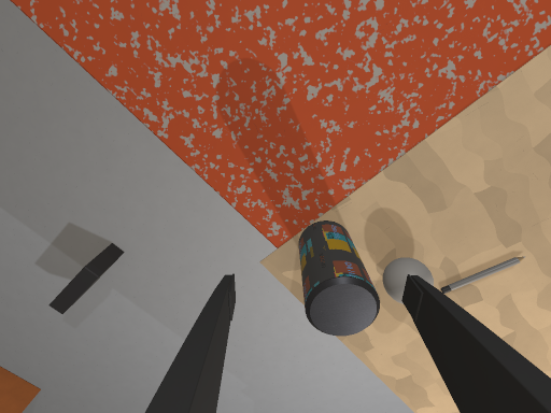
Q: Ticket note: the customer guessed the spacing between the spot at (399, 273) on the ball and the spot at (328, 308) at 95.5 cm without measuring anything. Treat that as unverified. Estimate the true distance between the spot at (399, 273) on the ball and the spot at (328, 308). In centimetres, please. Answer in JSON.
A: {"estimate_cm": 12.7}
